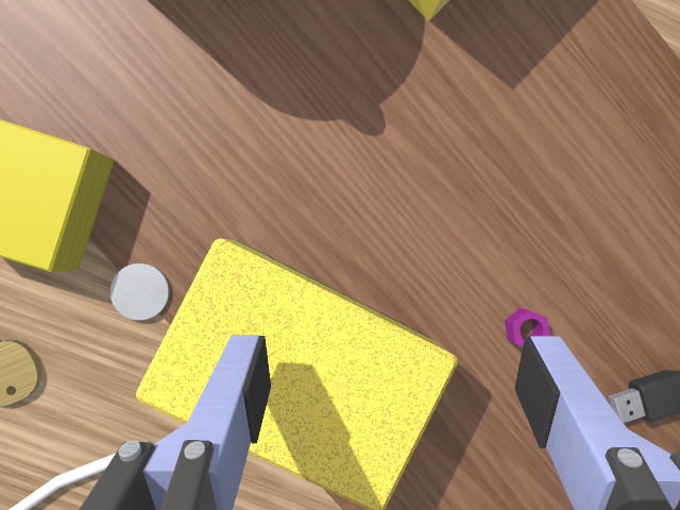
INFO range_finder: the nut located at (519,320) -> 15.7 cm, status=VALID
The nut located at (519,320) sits 15.7 cm from the camera.
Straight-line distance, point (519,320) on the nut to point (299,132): 10.2 cm.
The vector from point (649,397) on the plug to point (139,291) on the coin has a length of 18.3 cm.
